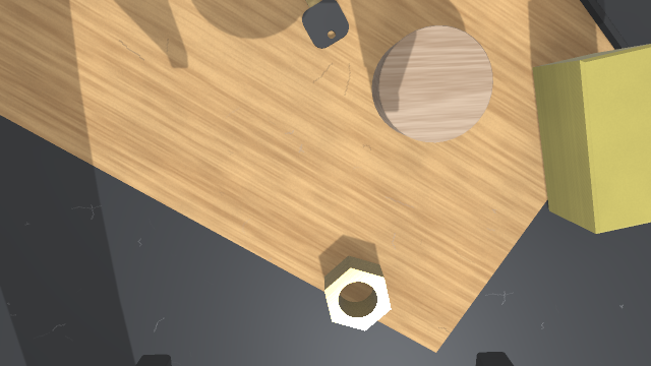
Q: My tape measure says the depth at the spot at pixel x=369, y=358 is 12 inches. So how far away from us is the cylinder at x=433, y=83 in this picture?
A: 9 inches
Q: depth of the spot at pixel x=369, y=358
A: 12 inches
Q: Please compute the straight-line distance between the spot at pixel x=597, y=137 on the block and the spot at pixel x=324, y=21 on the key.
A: 6.7 inches
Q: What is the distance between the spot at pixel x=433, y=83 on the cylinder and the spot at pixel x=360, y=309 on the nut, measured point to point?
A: 6.3 inches
